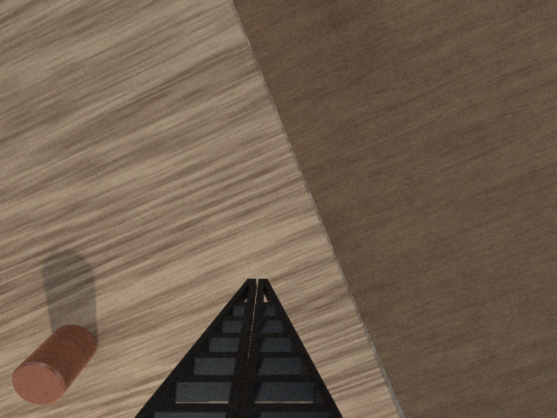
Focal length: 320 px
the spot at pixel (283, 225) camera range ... 0.219 meters.
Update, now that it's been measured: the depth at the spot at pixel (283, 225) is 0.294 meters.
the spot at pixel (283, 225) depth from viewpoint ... 0.294 meters.
